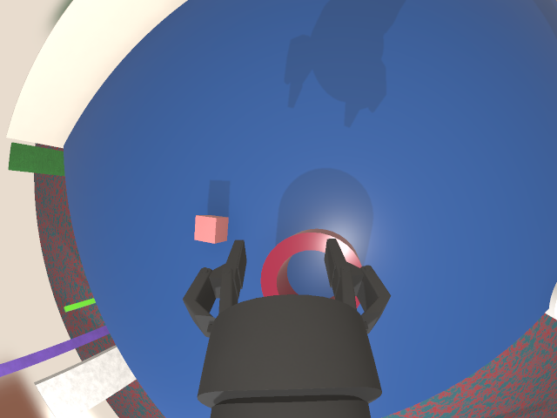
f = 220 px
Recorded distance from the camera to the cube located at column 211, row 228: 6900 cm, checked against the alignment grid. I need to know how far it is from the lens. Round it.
That 6900 cm doesn't fit this picture. I'd estimate 28 cm.
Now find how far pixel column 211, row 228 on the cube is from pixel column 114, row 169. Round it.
Approximately 31 cm.
